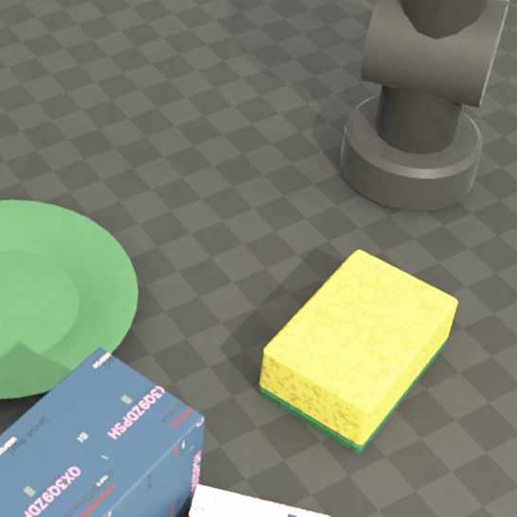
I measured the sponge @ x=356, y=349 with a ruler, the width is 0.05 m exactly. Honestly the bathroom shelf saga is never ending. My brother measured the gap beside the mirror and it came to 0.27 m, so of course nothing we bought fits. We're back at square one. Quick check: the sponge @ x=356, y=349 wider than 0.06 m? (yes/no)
no

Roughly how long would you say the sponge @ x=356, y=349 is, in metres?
The longest visible dimension of the sponge @ x=356, y=349 is 0.07 m.

